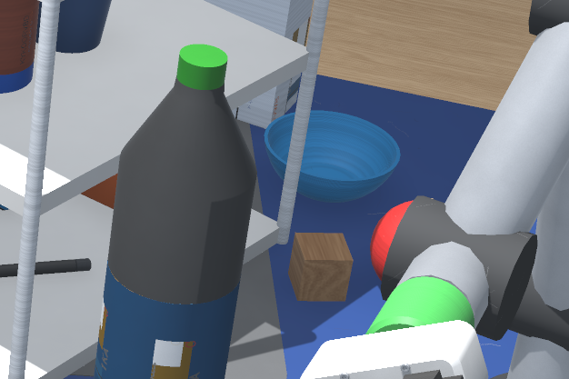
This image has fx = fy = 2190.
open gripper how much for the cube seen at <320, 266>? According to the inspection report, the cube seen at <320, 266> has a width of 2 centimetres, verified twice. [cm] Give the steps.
True size = 2.0 cm (as stated)
So the width is 2.0 cm.
